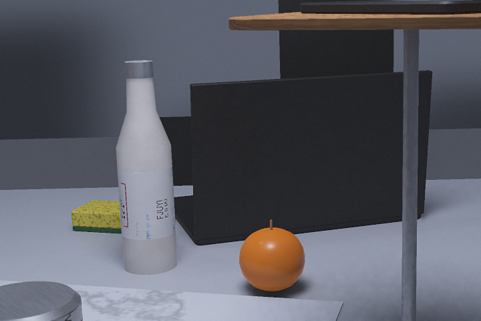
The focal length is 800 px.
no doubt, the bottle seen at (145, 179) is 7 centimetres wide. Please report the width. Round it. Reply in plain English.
Edge to edge, the bottle seen at (145, 179) spans 7 centimetres.
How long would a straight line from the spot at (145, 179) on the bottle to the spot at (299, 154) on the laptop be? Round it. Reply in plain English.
From the spot at (145, 179) on the bottle to the spot at (299, 154) on the laptop it is 25 centimetres.
